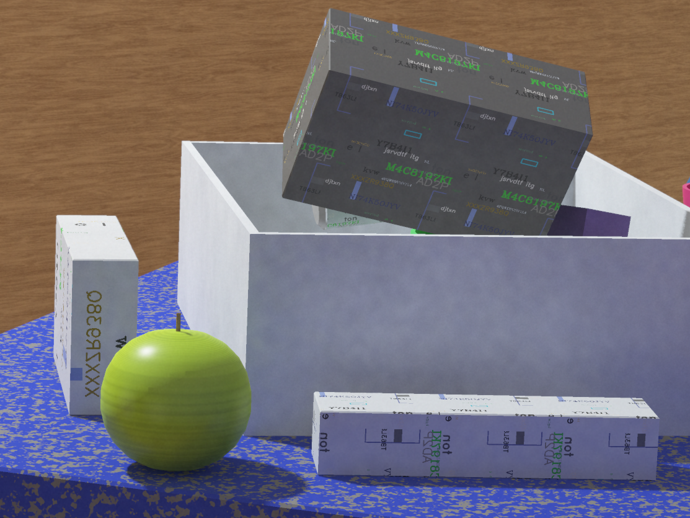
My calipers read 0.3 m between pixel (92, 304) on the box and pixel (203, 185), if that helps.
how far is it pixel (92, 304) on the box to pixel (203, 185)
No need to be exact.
I'll go with the given 0.3 m.
